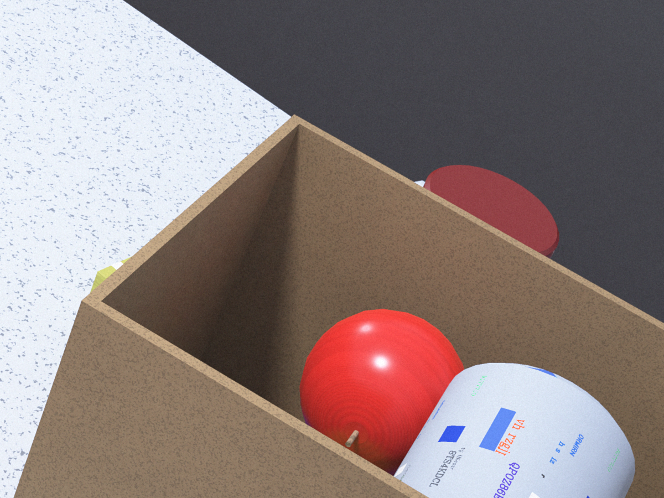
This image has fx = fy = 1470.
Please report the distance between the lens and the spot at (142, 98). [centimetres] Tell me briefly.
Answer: Roughly 100.5 cm.
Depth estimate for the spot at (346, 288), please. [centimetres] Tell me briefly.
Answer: About 74.2 cm from the camera.
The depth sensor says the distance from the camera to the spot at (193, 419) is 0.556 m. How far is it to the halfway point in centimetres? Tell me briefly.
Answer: Going by the figure you gave, it's 27.8 cm.
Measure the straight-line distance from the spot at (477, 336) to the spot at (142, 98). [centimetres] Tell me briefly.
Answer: It comes to 37.5 cm.
